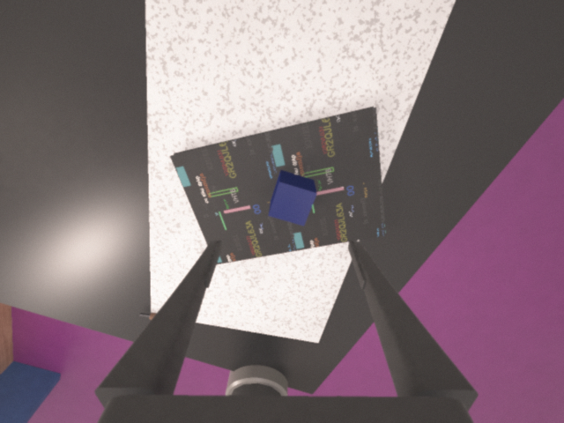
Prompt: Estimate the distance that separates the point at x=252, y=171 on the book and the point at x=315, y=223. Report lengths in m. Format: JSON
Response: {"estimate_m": 0.08}

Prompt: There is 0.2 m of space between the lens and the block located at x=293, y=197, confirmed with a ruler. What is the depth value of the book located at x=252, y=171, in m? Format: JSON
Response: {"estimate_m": 0.222}

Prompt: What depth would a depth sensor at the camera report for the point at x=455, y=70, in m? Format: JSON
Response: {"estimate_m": 0.194}

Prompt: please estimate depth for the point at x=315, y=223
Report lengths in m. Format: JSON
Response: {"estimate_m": 0.242}

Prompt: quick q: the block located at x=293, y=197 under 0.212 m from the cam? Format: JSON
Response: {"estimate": true}

